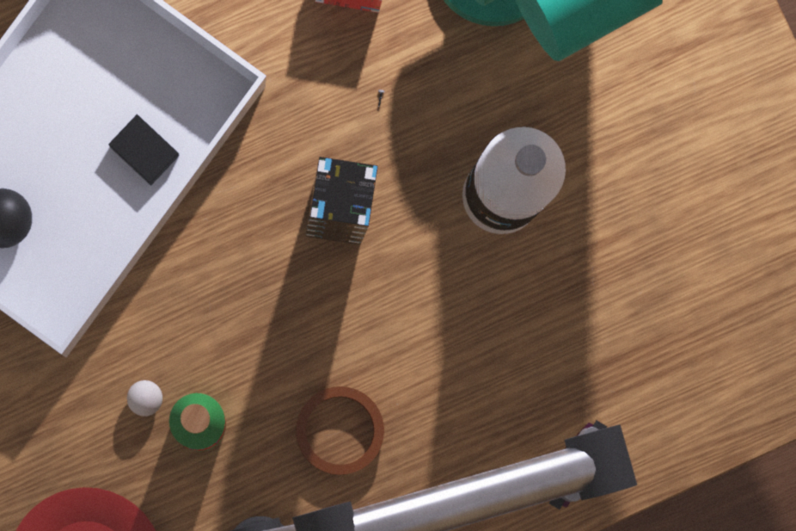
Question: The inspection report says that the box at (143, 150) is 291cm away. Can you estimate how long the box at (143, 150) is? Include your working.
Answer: Distance = 291.0 cm (as stated)
Endpoints: (122, 129), (165, 169)
Size in pixels = sqrt((165 - 122)**2 + (169 - 129)**2) = 59 px
Focal length ~ 2600 px
Actual size = distance * size in pixels / focal length = 291.0 * 59 / 2600 = 6.6 cm
